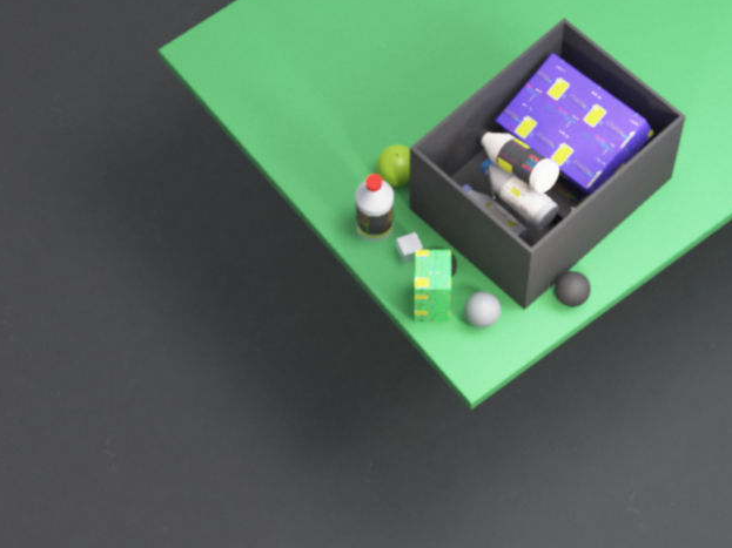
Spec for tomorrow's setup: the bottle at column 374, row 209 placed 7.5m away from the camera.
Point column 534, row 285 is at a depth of 3.77m.
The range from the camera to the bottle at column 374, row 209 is 3.79m.
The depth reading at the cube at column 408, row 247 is 3.85m.
